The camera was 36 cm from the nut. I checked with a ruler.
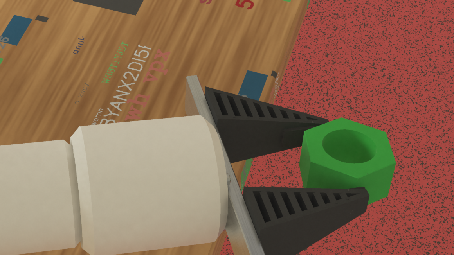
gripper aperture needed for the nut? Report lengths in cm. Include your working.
Distance from the camera = 36.0 cm, as given
Edges: (302, 146), (393, 171)
Size in the image = √((393 − 302)² + (171 − 146)²) = 94 px
Focal length ≈ 840 px
Real size = distance from the camera × size in the image ÷ focal length = 36.0 × 94 ÷ 840 = 4.0 cm
